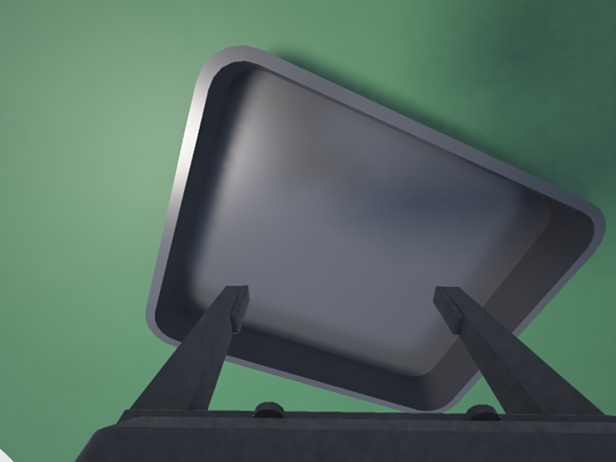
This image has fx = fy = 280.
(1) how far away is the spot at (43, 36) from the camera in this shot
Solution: Looks like 5.6 inches.
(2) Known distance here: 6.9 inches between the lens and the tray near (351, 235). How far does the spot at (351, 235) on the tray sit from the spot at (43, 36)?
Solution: I get 7.3 inches.
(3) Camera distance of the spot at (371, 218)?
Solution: 6.7 inches.
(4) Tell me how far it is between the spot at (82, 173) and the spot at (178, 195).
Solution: Straight line: 2.9 inches.
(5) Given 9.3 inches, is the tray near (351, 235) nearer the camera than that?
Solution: Yes
